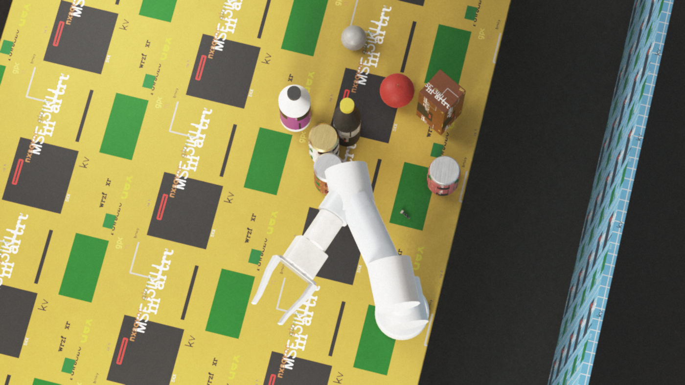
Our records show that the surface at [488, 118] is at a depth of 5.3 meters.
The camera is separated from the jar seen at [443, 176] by 4.49 meters.
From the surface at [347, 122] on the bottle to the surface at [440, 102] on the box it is 0.2 meters.
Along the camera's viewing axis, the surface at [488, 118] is 5.3 meters out.
